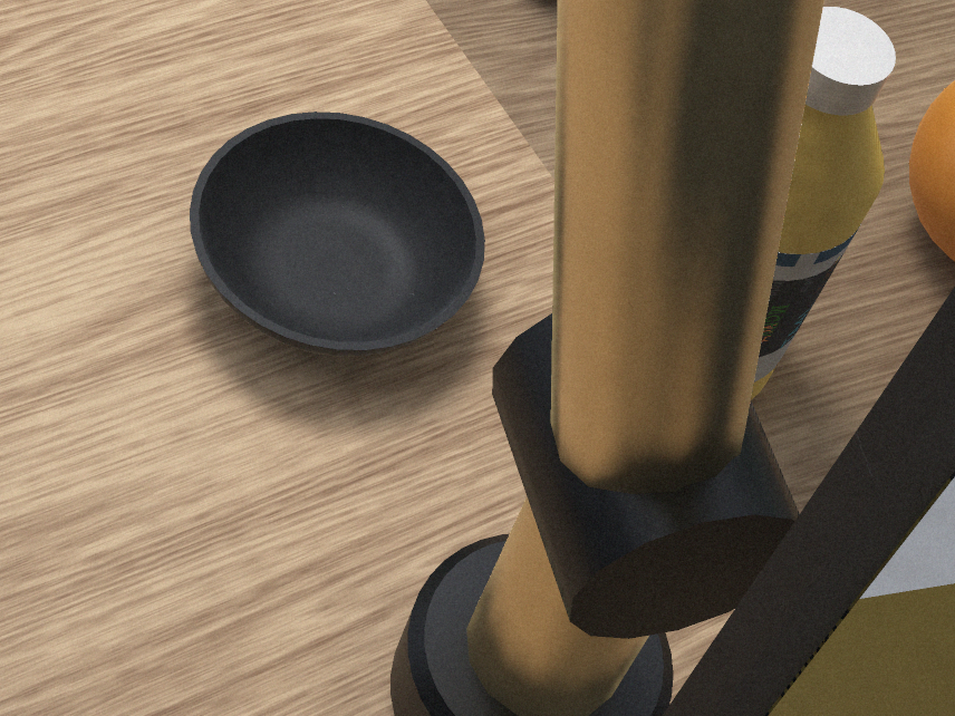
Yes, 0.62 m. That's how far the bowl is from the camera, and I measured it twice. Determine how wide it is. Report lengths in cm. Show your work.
Distance ~ 62.0 cm, as given
Endpoints: (193, 191), (479, 277)
Size in pixels = sqrt((479 - 193)**2 + (277 - 191)**2) = 299 px
Focal length ~ 1990 px
Actual size = distance * size in pixels / focal length = 62.0 * 299 / 1990 = 9.3 cm
